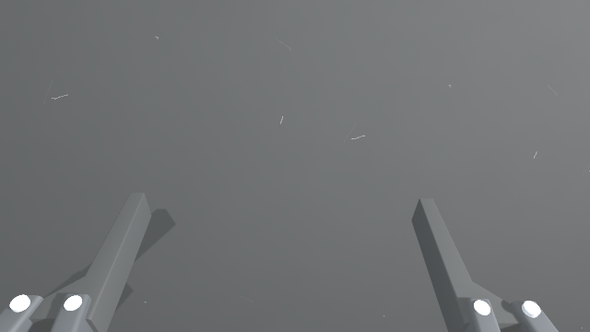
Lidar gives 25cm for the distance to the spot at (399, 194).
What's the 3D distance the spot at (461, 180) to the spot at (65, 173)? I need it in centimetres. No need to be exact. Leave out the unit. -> 25
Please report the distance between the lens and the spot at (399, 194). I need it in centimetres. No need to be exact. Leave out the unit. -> 25
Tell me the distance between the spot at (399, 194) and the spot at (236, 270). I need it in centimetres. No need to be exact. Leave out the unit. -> 12
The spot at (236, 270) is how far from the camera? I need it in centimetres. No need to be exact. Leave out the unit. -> 26
